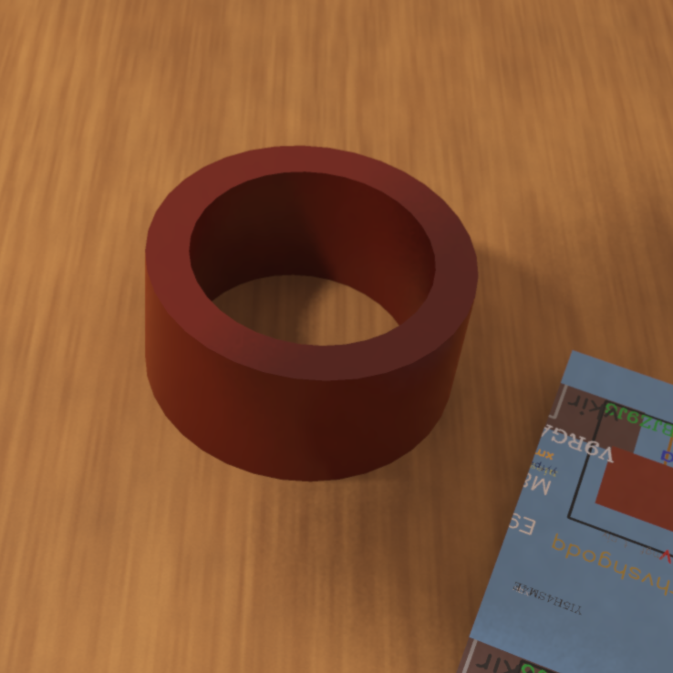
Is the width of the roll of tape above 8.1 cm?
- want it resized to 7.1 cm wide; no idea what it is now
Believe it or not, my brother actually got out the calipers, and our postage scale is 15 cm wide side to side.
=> yes
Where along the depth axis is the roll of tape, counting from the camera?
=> about 38 cm
